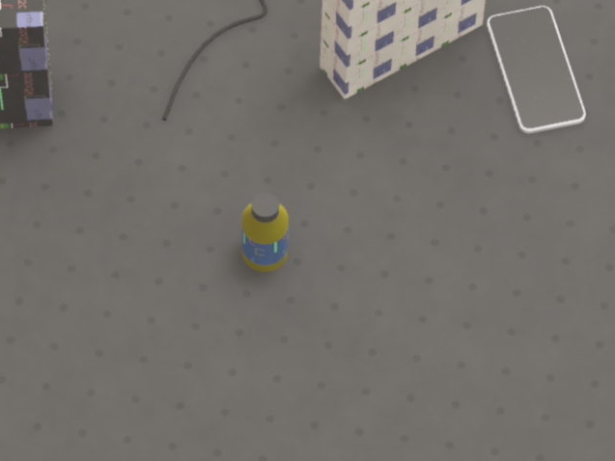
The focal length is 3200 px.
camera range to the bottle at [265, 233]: 3.45 metres.
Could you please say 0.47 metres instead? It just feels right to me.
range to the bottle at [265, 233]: 3.45 metres.
